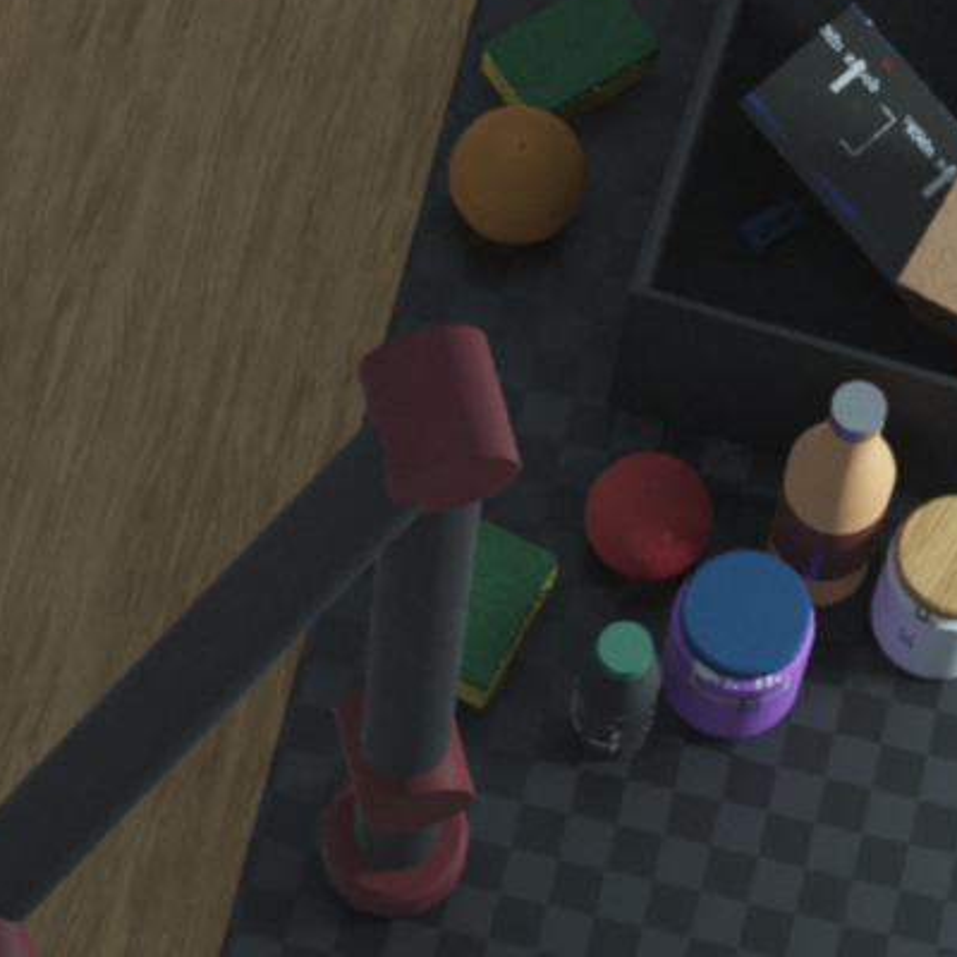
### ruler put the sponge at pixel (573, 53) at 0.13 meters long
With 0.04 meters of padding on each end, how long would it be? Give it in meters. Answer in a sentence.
Going by the figure you gave, it's 0.21 meters.

